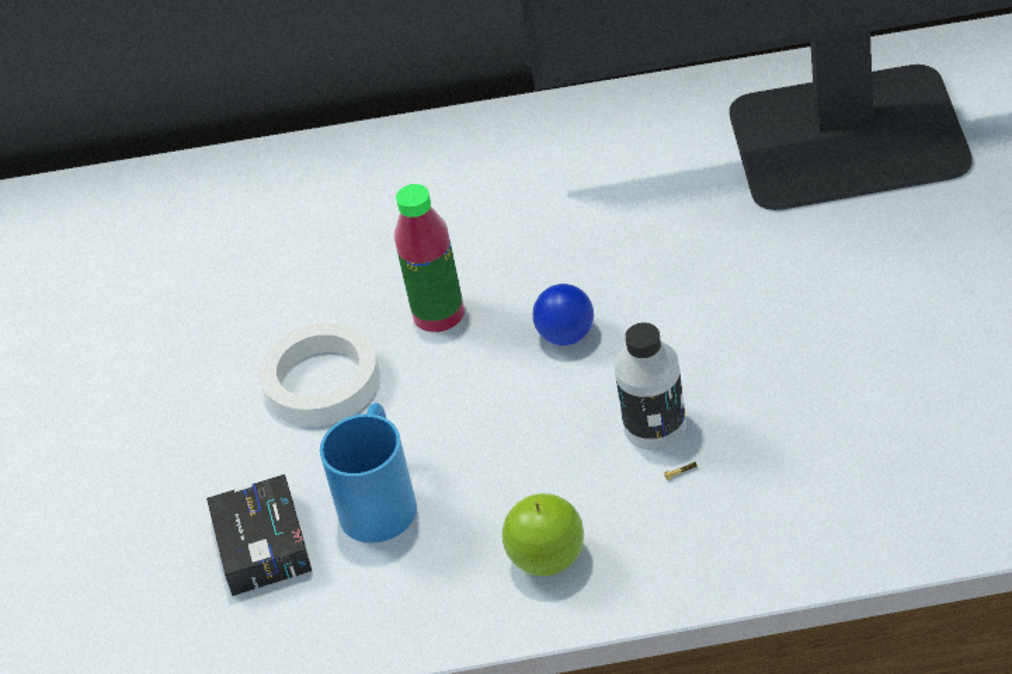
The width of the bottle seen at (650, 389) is 5cm.
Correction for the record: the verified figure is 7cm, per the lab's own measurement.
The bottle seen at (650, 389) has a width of 7cm.
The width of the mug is 9cm.
